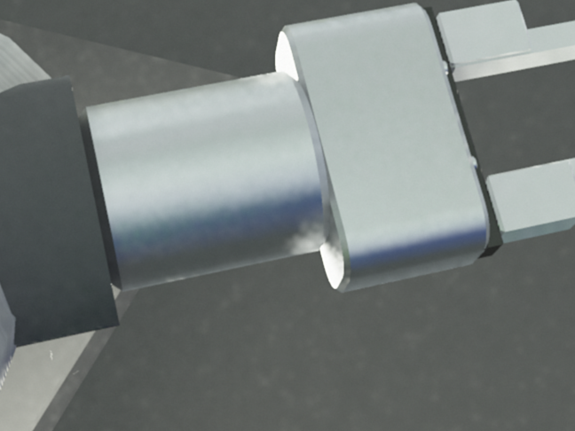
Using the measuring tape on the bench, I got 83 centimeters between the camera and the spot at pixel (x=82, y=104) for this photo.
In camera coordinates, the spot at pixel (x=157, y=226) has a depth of 30 centimeters.
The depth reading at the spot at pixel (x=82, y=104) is 83 centimeters.
